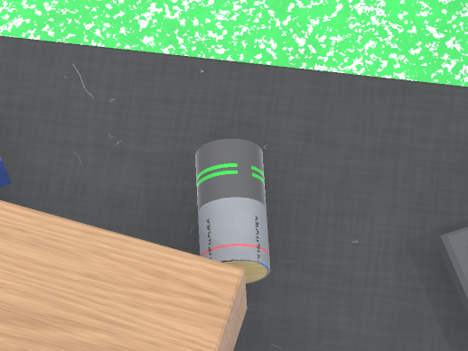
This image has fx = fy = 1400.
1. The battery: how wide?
About 25 mm
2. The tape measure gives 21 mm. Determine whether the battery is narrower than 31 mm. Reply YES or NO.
YES
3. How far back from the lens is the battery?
About 427 mm
